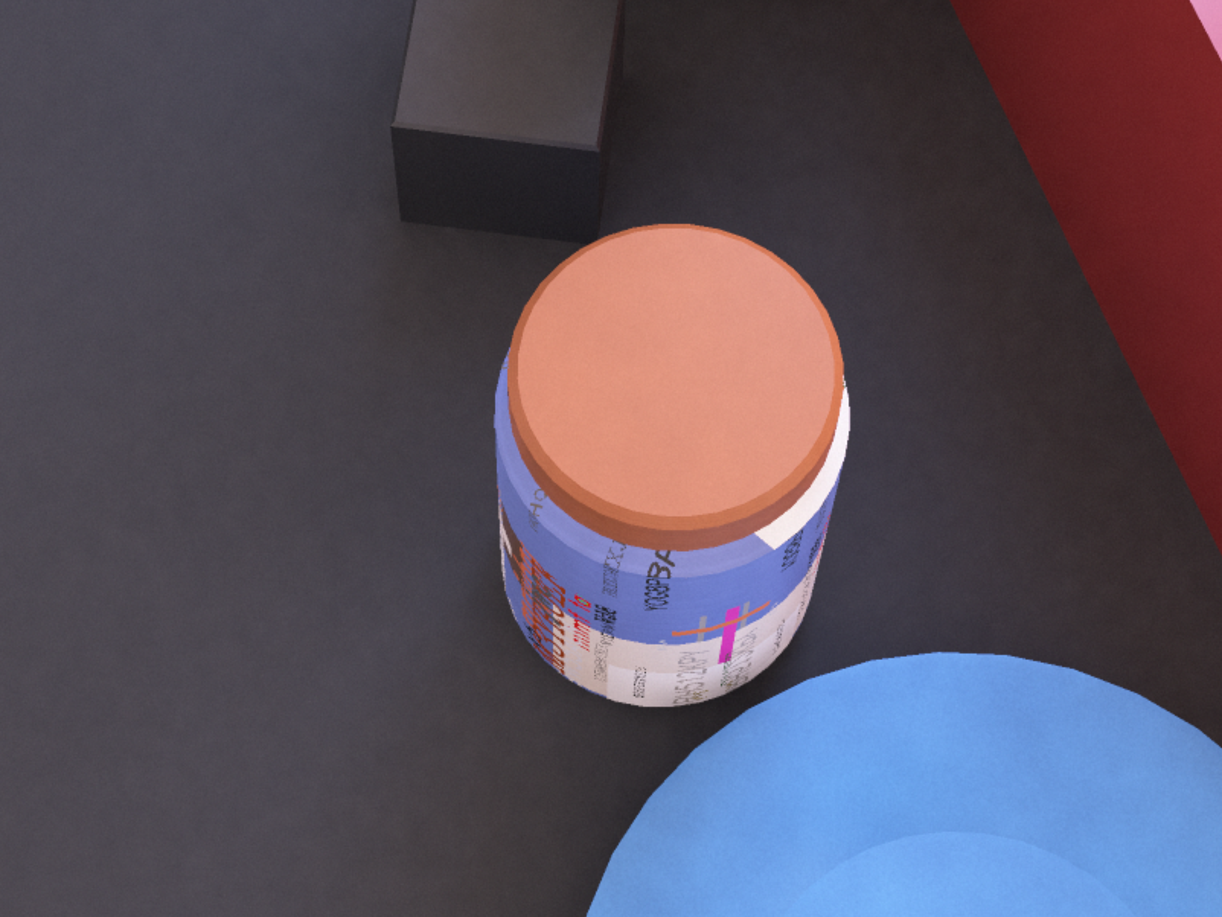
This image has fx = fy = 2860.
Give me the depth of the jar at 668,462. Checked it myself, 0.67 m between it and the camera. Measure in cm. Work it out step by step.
Distance ≈ 67.0 cm (given)
There's nothing to calculate: the depth is 67.0 cm.
